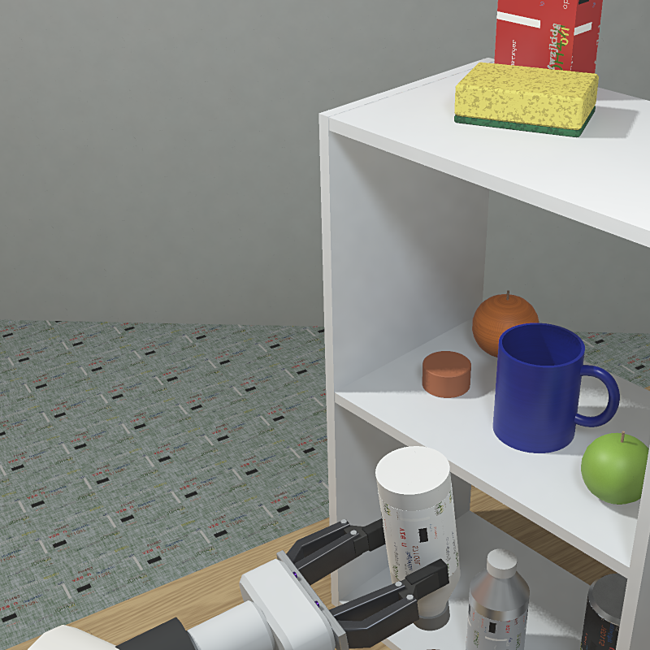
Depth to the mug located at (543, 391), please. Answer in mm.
950 millimetres.
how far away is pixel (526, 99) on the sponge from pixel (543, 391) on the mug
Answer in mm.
256 millimetres.
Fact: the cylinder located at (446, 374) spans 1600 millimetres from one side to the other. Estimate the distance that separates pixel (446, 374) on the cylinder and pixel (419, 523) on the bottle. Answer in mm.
331 millimetres.
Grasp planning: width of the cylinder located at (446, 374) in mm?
I think there's been a mix-up: it looks like 47 millimetres, not 1600 millimetres.
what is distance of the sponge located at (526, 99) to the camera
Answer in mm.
876 millimetres.
